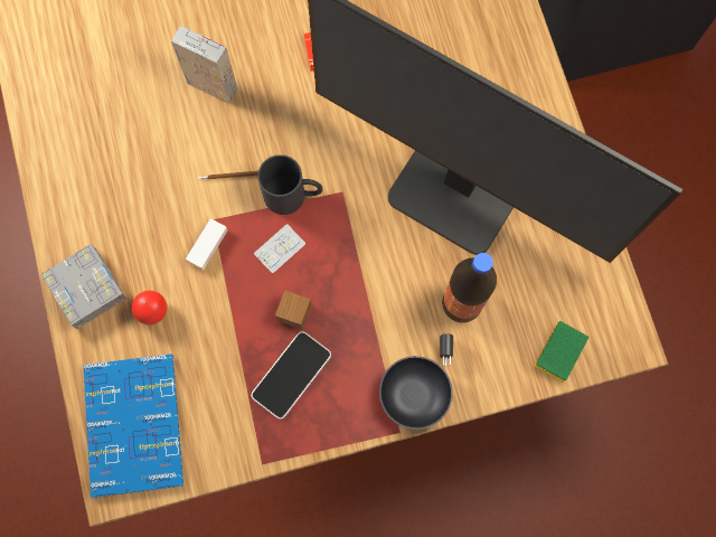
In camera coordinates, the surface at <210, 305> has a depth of 1.8 m.
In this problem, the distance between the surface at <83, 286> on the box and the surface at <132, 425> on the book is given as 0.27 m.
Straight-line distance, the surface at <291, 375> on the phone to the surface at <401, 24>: 0.74 m.
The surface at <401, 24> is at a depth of 1.95 m.
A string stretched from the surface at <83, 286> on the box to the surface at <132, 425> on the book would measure 0.27 m.
